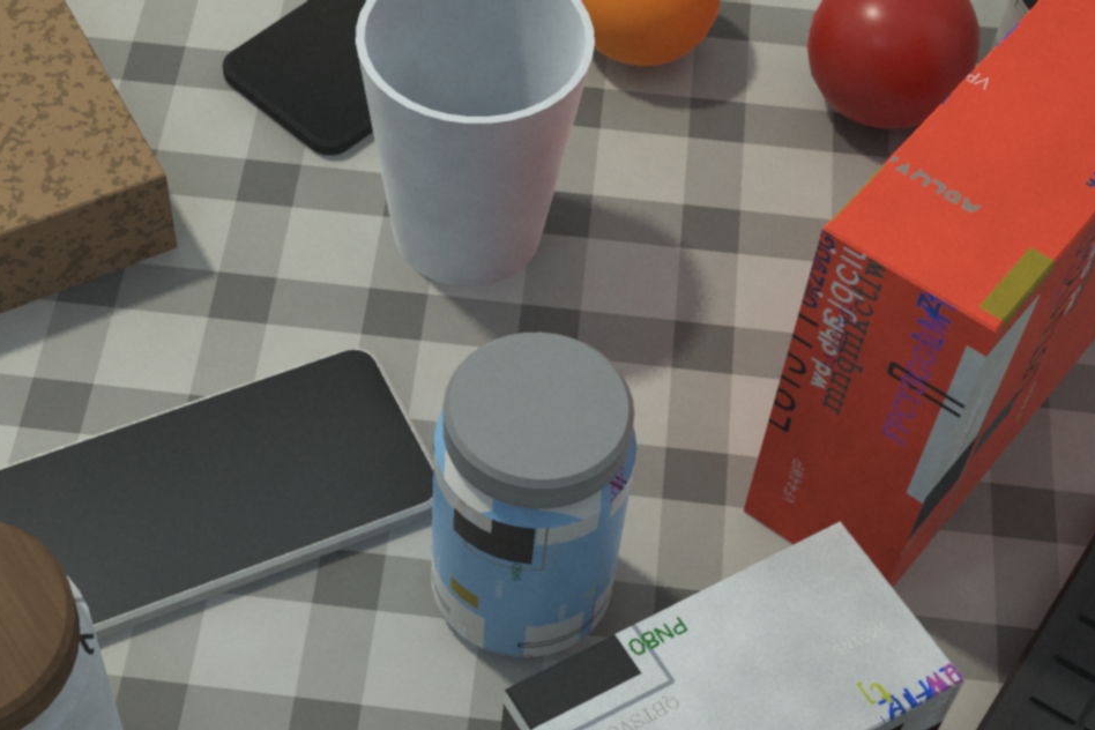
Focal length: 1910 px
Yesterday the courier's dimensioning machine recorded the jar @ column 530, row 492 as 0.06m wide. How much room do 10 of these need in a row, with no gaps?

0.6m

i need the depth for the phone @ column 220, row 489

0.673m

